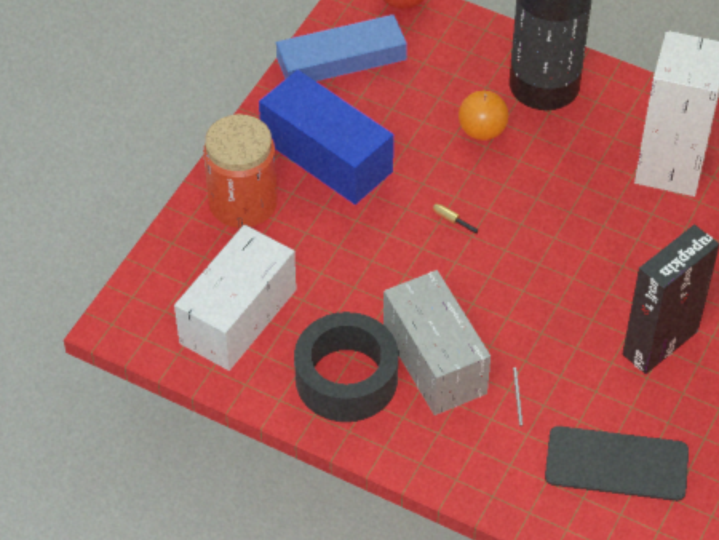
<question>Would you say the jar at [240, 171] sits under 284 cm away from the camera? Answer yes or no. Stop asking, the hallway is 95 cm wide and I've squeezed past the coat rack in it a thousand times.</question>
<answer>Yes.</answer>
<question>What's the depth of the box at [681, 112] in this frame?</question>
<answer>About 218 cm.</answer>
